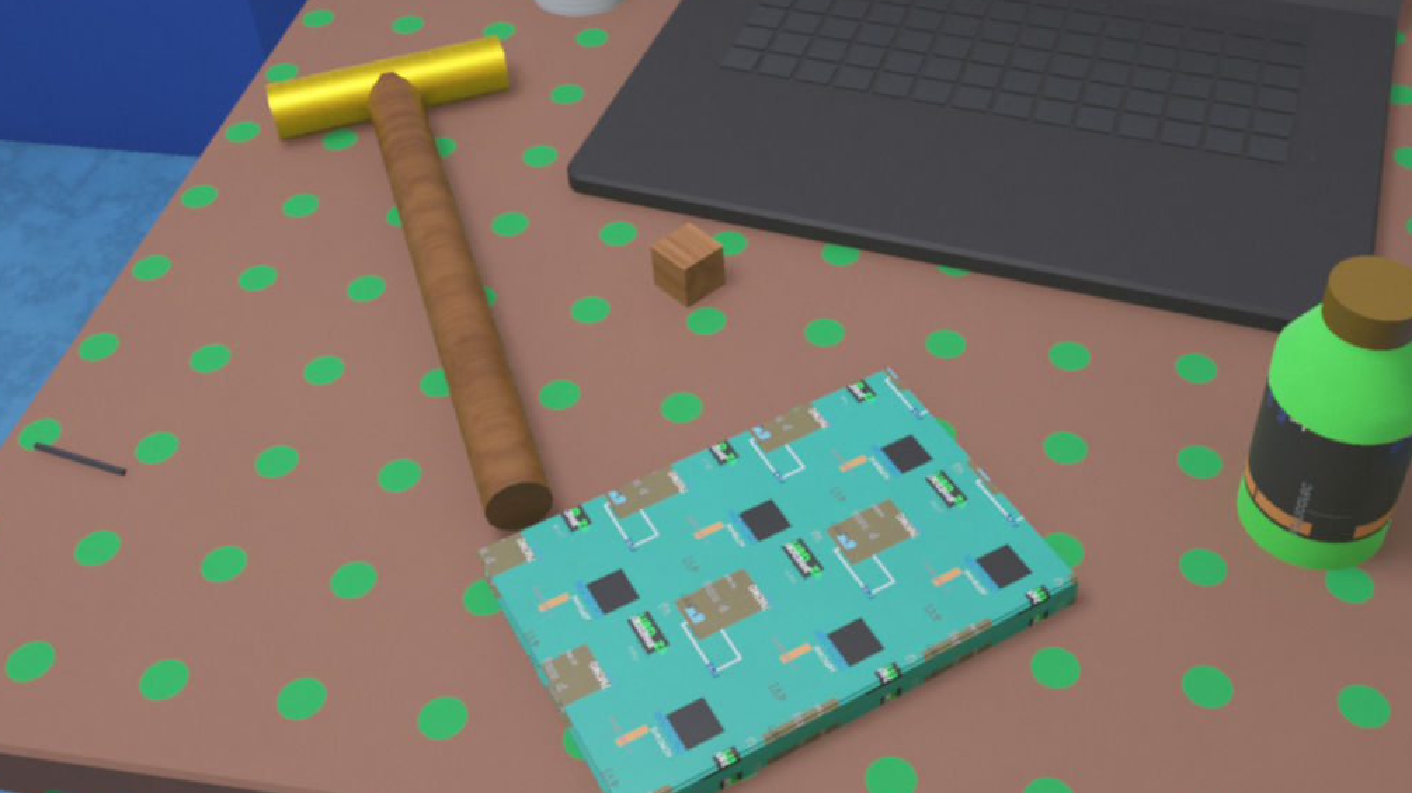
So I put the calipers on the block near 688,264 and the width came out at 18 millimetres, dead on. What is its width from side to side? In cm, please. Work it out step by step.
Real span: about 1.8 cm (your figure)
No estimate is needed, so the answer is 1.8 cm.
